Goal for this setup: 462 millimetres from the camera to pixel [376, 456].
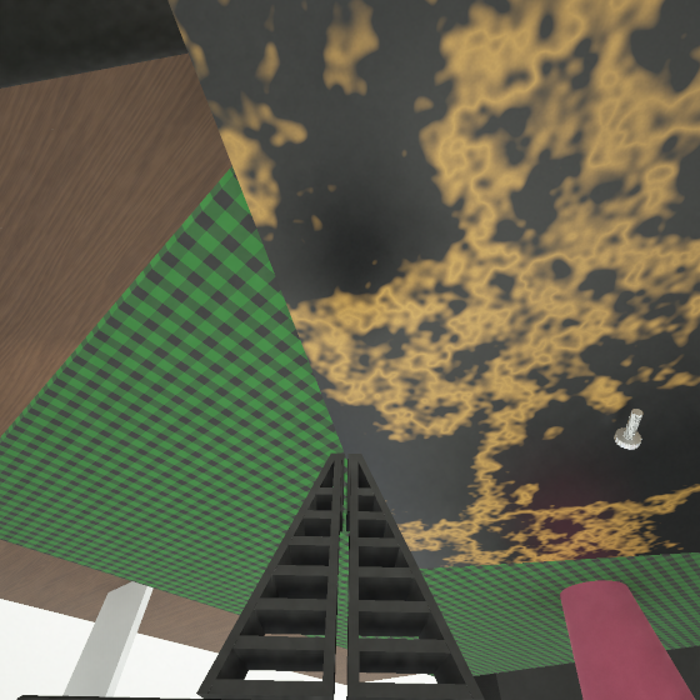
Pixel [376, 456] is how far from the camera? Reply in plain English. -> 195 millimetres from the camera.
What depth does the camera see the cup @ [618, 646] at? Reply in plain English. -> 261 millimetres.
